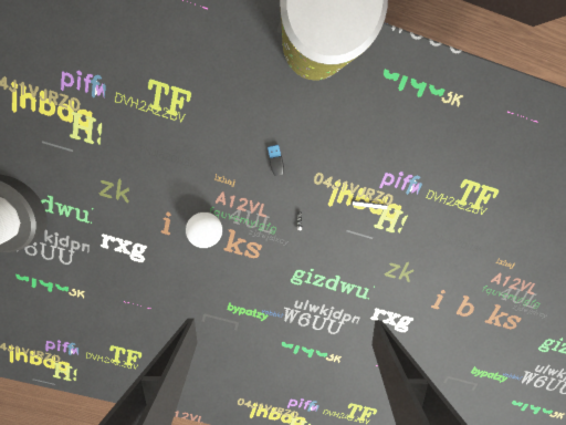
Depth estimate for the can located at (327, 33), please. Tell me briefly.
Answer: 187 mm, roughly.
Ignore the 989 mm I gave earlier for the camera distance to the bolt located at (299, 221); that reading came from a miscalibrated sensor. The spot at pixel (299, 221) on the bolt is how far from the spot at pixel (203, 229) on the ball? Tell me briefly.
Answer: I get 108 mm.
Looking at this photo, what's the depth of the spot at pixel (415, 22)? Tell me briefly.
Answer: Its depth is about 939 mm.
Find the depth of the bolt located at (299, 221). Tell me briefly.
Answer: The bolt located at (299, 221) sits about 352 mm away.
